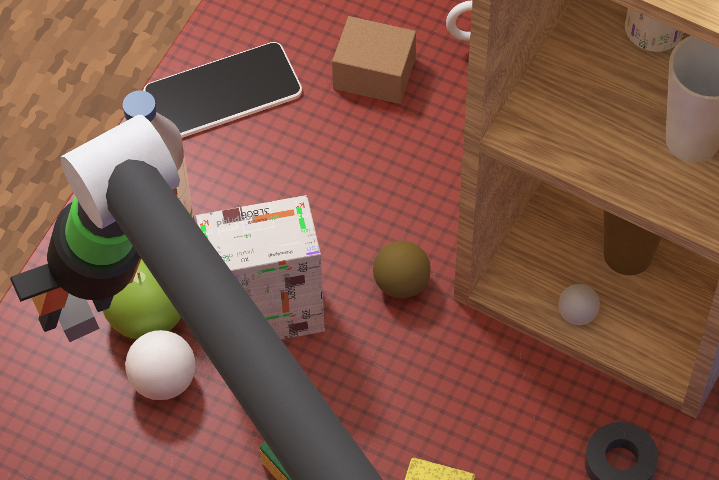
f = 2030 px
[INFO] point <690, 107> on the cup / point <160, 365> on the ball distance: 0.56 m.
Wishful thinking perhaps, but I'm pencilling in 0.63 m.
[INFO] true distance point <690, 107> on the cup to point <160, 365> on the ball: 0.56 m.
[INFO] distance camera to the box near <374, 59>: 2.1 m.
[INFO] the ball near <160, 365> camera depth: 1.91 m.
